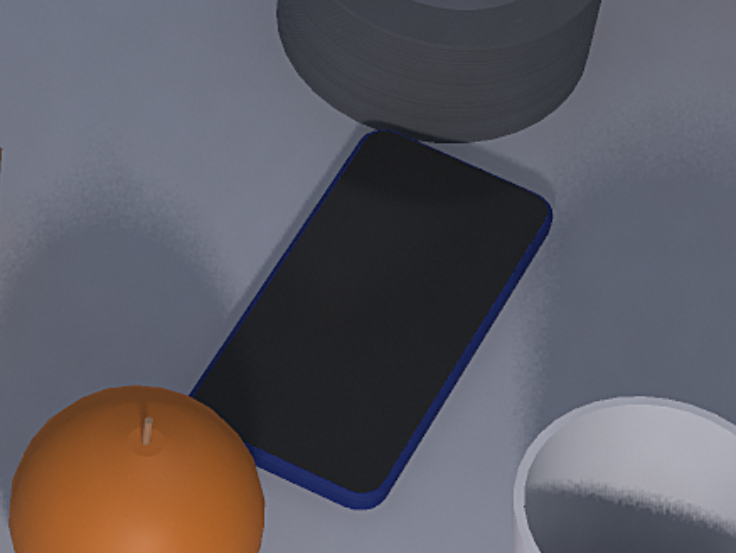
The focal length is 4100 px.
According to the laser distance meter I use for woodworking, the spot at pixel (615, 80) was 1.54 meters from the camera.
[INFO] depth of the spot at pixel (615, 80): 1.54 meters.
